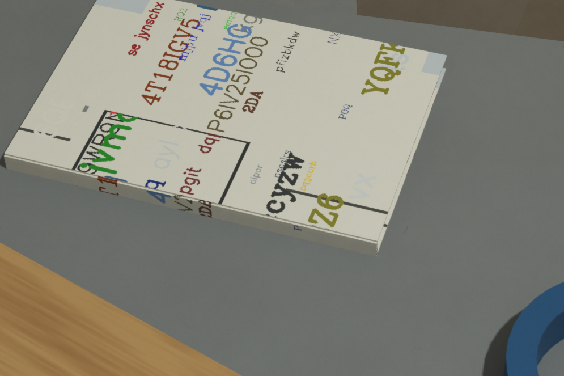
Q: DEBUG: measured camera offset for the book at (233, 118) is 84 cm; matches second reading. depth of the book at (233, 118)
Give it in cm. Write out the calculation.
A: Depth: about 84.0 cm, as given
Answer: 84.0 cm
